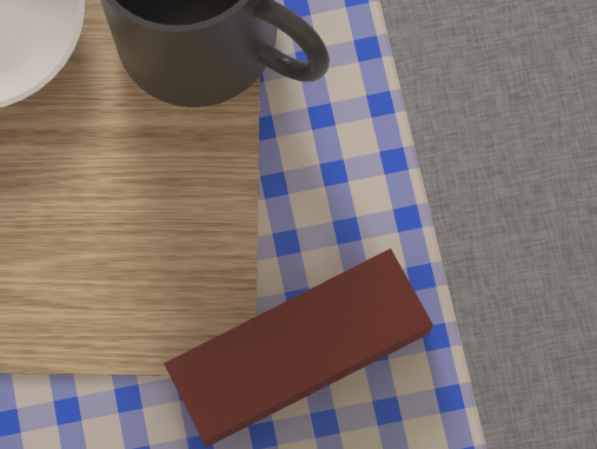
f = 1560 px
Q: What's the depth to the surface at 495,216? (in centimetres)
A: 168.8
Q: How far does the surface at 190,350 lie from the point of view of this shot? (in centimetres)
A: 72.9
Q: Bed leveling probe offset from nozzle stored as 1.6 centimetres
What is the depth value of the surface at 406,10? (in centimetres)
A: 174.8
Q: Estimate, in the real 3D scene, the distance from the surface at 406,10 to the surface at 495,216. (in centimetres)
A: 25.3
